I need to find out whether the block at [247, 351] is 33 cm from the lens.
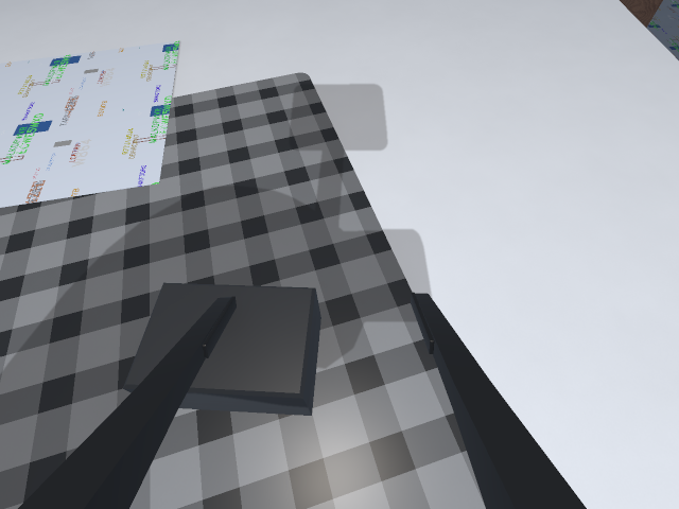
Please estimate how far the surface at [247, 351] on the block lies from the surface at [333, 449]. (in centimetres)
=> 5.7 cm.
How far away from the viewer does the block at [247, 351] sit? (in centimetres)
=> 14.9 cm.
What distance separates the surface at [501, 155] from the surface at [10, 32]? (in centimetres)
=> 53.2 cm.
